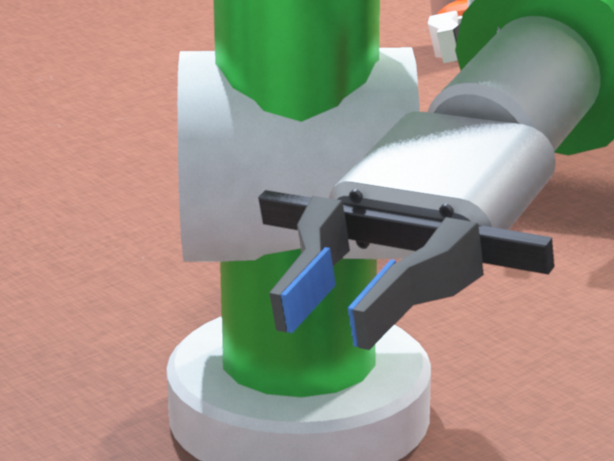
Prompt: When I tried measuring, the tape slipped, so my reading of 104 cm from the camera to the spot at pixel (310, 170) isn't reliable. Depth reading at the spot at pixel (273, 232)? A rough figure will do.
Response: 81 cm

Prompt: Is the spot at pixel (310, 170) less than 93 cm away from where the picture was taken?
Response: Yep

